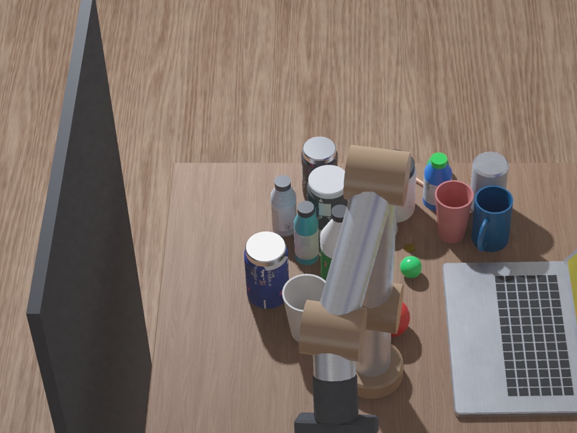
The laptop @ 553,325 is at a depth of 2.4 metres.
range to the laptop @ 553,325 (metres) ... 2.4
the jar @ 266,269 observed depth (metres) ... 2.4
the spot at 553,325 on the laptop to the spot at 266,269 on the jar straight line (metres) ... 0.4
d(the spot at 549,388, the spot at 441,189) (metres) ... 0.4
